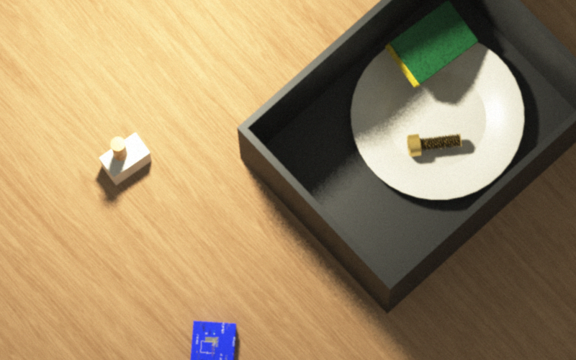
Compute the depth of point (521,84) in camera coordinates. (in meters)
4.11 m
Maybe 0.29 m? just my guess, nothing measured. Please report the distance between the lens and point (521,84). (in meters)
4.11 m
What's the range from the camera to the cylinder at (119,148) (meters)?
3.99 m
